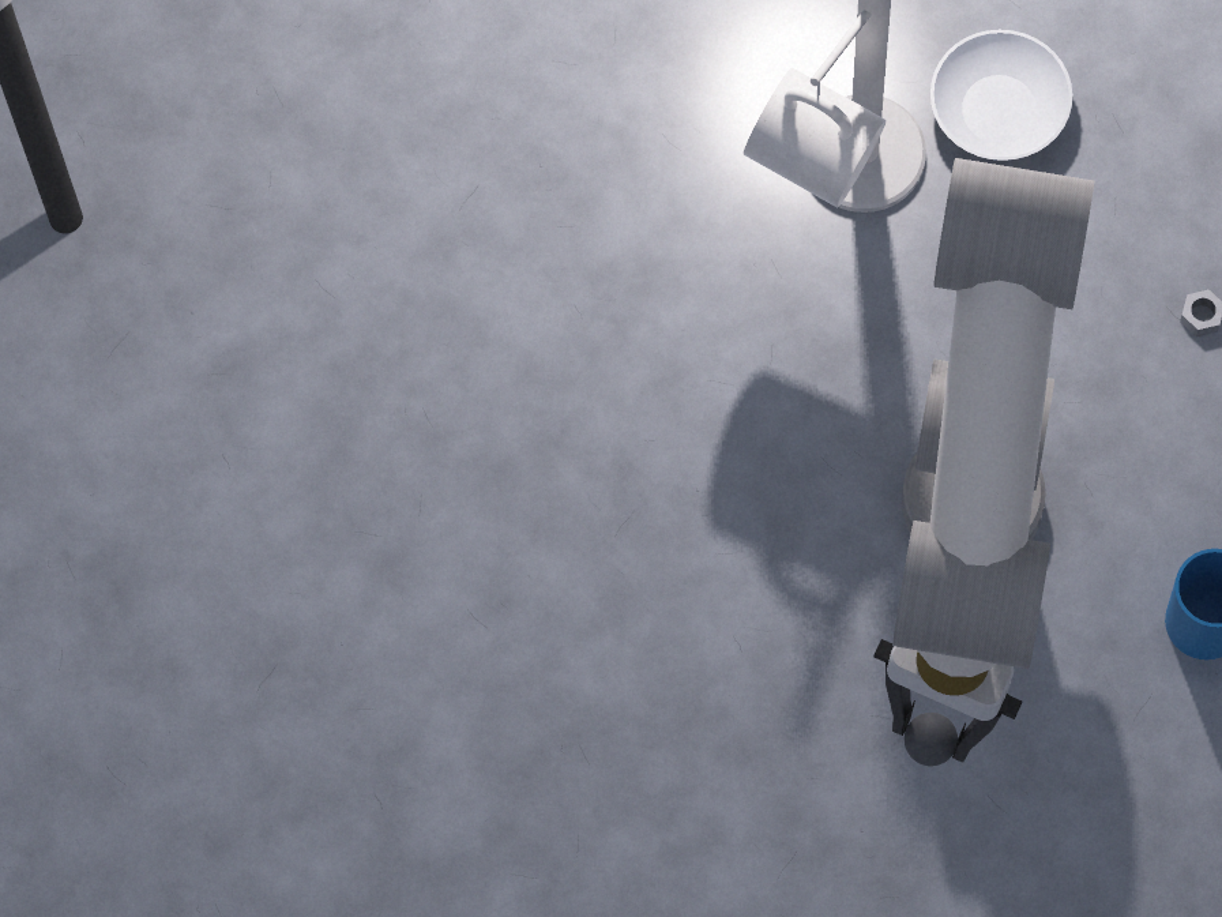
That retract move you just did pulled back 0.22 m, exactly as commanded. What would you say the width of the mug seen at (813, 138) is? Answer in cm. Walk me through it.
Depth ≈ 363.9 cm
Endpoints: (765, 109), (864, 165)
Size in pixels = √((864 − 765)² + (165 − 109)²) = 114 px
Focal length ≈ 4690 px
Real size = depth × size in pixels / focal length = 363.9 × 114 / 4690 = 8.8 cm
